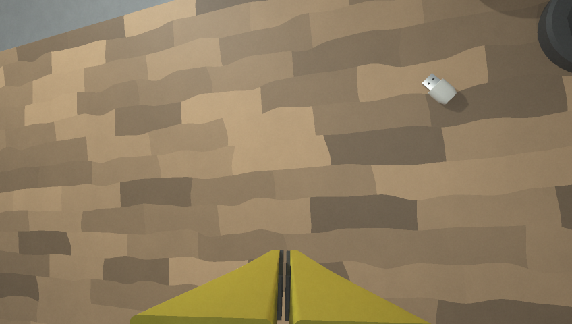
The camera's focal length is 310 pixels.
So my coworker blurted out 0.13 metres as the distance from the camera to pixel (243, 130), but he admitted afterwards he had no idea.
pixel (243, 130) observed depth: 0.39 metres.
